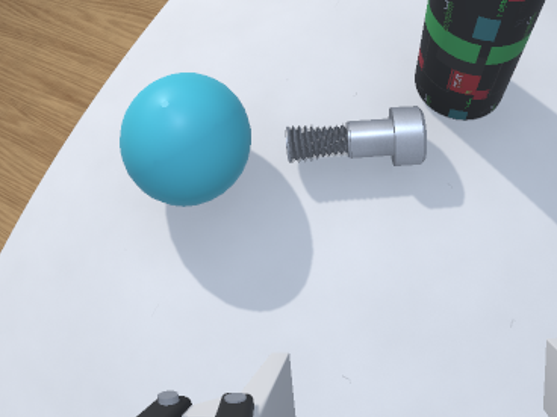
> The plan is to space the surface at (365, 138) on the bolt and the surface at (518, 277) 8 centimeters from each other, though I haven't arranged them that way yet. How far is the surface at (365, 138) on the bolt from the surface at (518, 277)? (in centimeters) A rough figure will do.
11
